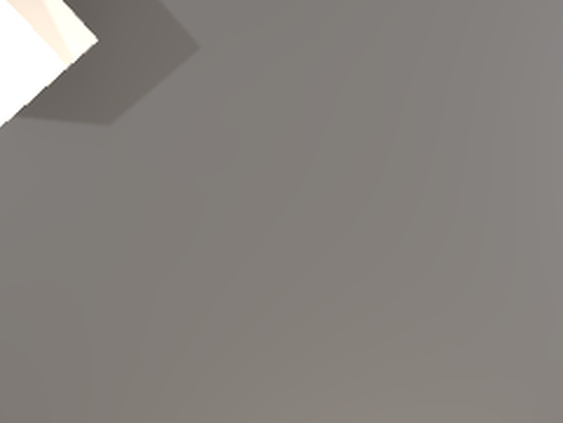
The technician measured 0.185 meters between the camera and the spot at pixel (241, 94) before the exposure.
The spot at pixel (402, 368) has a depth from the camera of 0.199 meters.
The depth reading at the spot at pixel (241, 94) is 0.185 meters.
